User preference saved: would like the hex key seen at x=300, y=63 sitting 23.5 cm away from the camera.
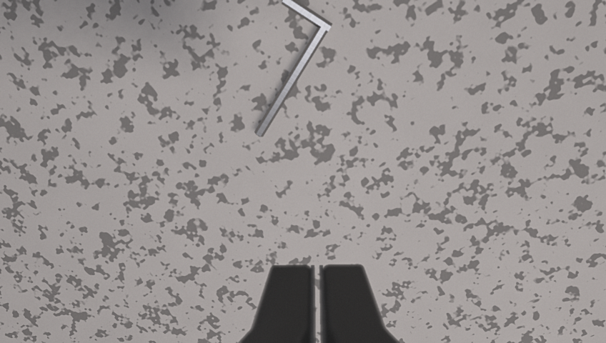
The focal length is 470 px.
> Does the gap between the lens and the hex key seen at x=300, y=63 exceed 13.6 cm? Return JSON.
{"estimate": true}
